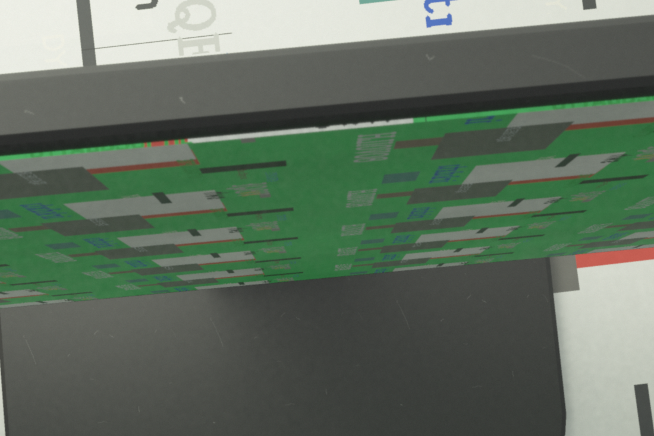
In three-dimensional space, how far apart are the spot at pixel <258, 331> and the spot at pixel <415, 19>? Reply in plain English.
A string stretched from the spot at pixel <258, 331> to the spot at pixel <415, 19> would measure 14.2 cm.
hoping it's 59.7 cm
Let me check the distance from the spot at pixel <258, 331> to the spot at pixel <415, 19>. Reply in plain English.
Taking depth into account, the spot at pixel <258, 331> and the spot at pixel <415, 19> are 14.2 cm apart.
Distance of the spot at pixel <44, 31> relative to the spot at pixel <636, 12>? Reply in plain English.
Measured in 3D, the distance from the spot at pixel <636, 12> to the spot at pixel <44, 31> is 24.1 cm.
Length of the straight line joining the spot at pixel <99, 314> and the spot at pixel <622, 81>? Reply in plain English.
Taking depth into account, the spot at pixel <99, 314> and the spot at pixel <622, 81> are 46.2 cm apart.
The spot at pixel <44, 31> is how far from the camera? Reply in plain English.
The spot at pixel <44, 31> has a depth from the camera of 63.6 cm.
